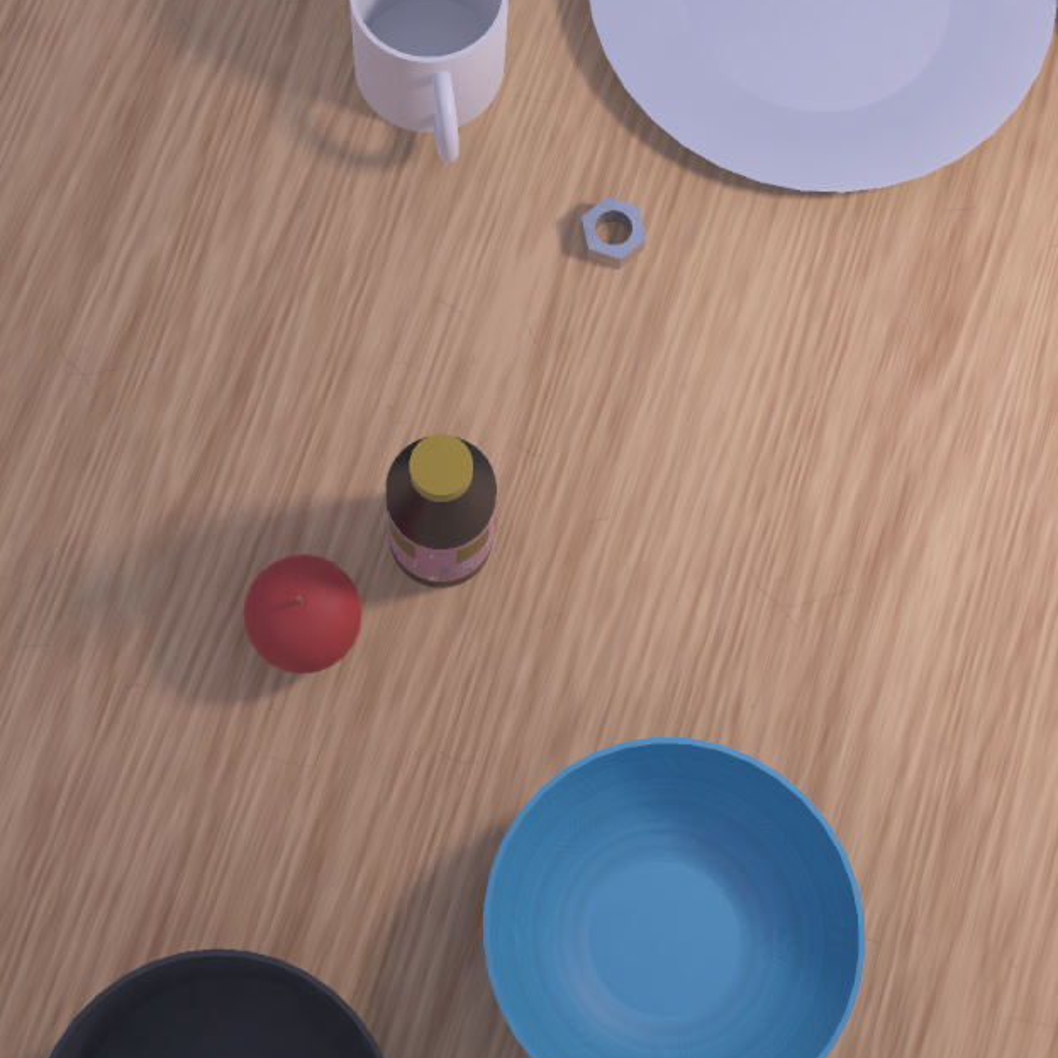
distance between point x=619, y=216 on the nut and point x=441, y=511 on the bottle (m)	0.24
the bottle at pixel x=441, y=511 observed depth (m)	1.2
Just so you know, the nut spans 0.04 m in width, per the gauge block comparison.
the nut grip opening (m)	0.04
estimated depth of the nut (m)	1.49
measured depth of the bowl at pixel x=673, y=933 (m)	1.36
